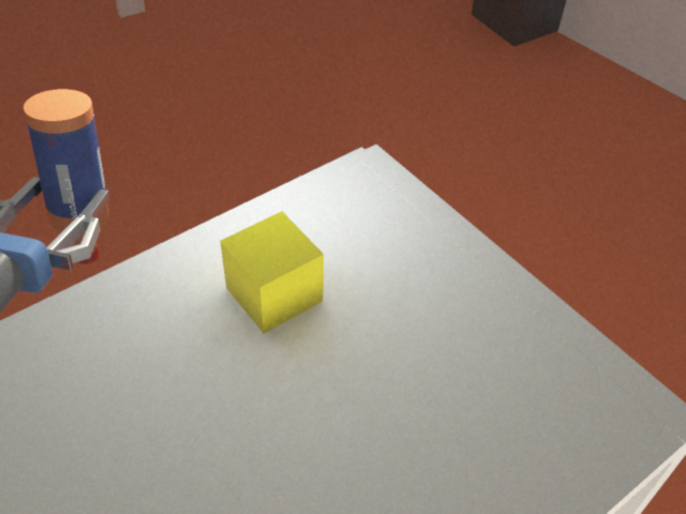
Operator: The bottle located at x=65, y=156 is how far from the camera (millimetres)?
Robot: approximately 828 mm
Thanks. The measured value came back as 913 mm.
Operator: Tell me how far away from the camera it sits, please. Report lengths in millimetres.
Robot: 913 mm
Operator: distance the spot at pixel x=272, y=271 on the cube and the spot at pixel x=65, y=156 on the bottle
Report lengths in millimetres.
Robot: approximately 608 mm
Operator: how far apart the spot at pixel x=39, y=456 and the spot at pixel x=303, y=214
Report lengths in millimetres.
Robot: approximately 206 mm
